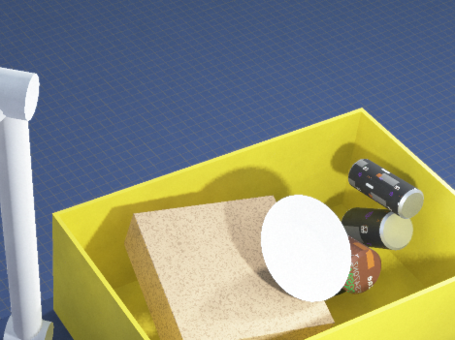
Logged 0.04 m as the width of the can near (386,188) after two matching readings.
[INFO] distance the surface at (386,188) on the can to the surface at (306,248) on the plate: 0.15 m
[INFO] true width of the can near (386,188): 0.04 m
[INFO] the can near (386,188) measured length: 0.11 m
